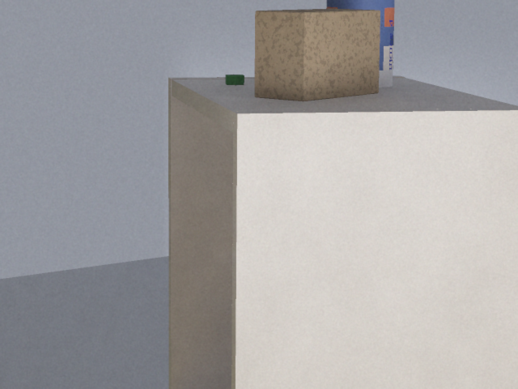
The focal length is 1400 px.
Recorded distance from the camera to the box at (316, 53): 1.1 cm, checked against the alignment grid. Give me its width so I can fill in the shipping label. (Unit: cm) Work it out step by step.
1.1 cm can't be right, so I'll go by the picture.
Depth ~ 111.9 cm
Edge pixels: (317, 9), (317, 99)
Size in pixels = 99 - 9 = 90 px
Actual size = depth * size in pixels / focal length = 111.9 * 90 / 1400 = 7.2 cm
